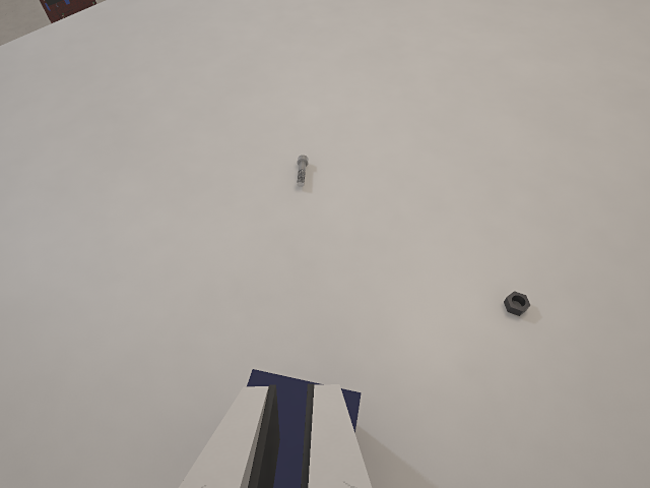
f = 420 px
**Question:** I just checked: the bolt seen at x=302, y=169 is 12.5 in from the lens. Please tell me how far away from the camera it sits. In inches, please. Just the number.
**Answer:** 12.5

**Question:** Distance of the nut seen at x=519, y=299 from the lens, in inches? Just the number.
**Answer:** 9.8

